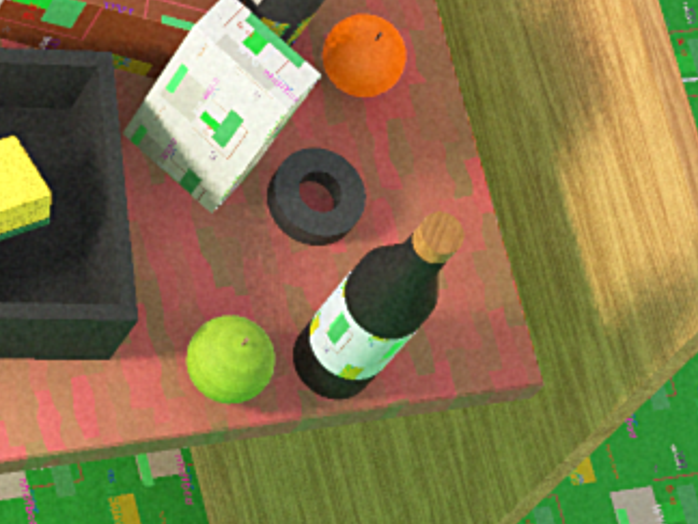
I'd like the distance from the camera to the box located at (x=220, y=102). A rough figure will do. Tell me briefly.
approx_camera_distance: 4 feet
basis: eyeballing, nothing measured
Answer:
It's roughly 10 feet from the lens.
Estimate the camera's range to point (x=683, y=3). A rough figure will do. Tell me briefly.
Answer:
About 15 feet.
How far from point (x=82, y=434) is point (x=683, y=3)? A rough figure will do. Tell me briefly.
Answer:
Approximately 5 feet.
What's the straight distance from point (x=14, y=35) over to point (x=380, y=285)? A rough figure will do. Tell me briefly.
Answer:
It comes to 1 foot.
